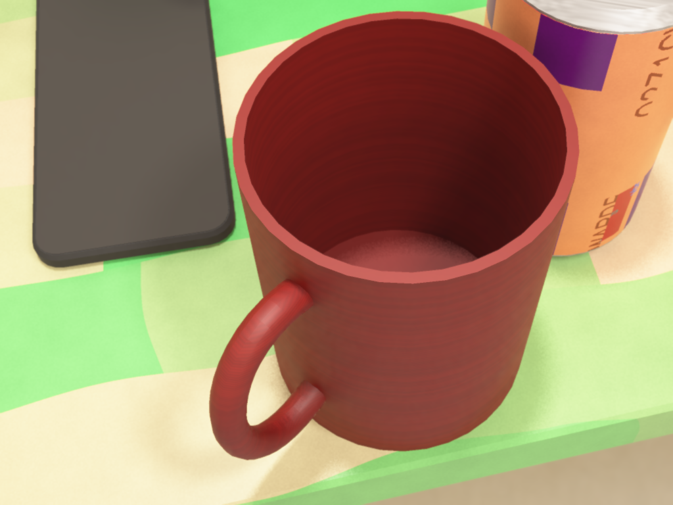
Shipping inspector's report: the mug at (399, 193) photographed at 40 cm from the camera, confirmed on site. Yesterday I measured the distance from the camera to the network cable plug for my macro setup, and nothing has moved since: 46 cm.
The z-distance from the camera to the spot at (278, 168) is 34.1 cm.
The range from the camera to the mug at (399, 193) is 40 cm.
